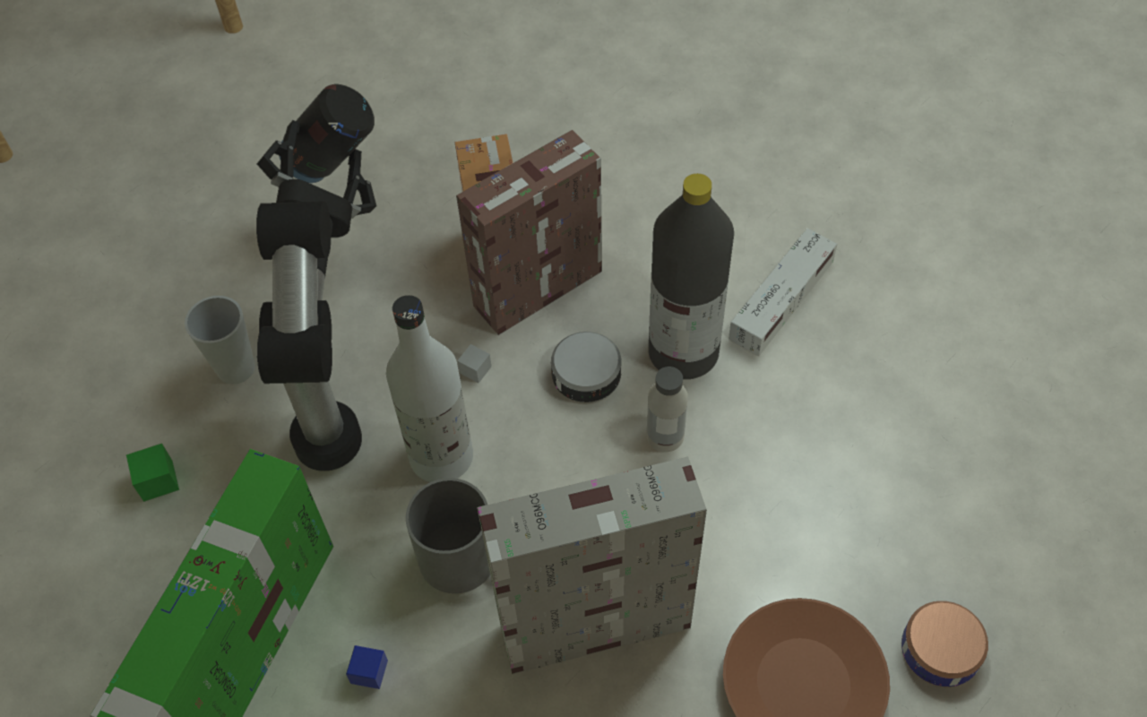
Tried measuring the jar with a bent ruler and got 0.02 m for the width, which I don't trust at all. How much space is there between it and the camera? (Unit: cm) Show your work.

Real span ≈ 7.2 cm
Edge pixels: (303, 112), (348, 155)
Span in the image = √((348 - 303)² + (155 - 112)²) = 62 px
Focal length ≈ 1290 px
Distance from the camera = focal length · real span / span in the image = 1290 · 7.2 / 62 = 149.8 cm
